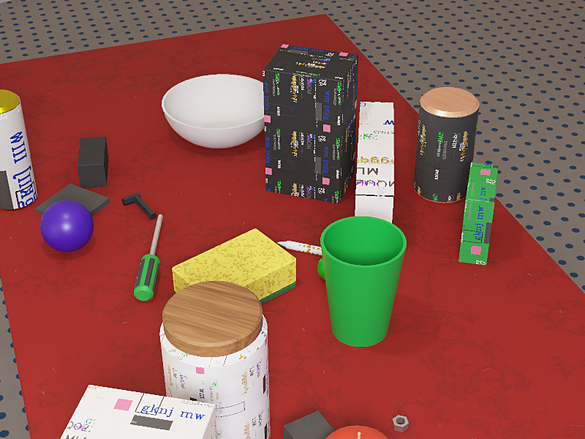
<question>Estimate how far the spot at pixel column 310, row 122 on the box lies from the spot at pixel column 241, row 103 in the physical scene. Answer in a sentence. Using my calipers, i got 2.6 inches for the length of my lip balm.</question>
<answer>I'd say 9.1 inches.</answer>
